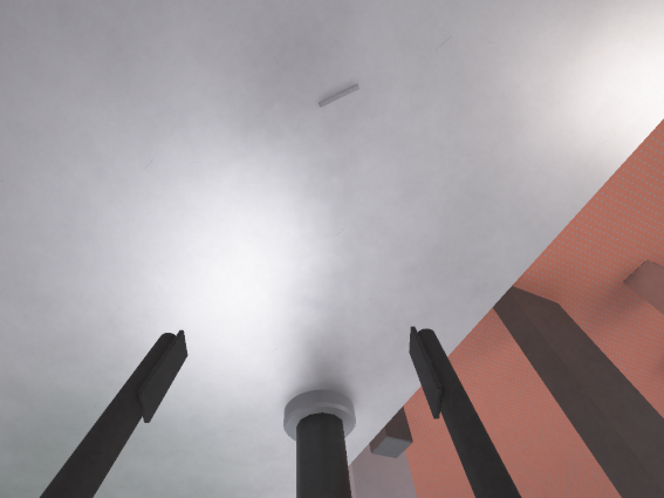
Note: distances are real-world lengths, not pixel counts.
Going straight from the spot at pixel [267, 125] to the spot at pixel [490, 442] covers 24.1 cm.
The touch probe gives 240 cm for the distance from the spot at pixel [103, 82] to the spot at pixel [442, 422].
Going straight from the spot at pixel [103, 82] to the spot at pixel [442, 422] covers 240 cm.
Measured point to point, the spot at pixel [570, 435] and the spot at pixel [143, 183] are 297.1 cm apart.
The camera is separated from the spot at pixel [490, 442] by 8.5 cm.
